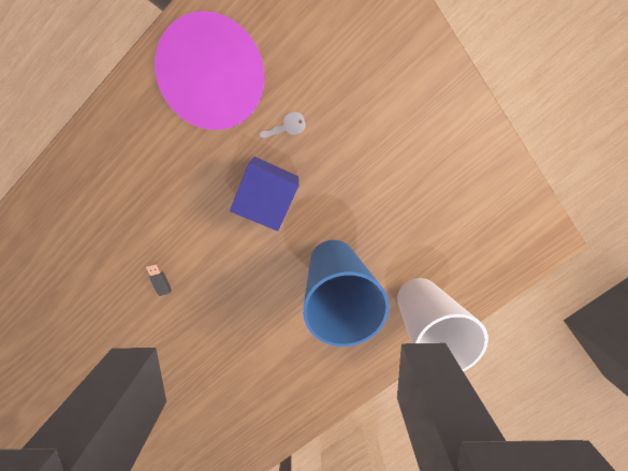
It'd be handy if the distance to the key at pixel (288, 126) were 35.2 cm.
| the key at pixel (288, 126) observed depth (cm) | 33.6 |
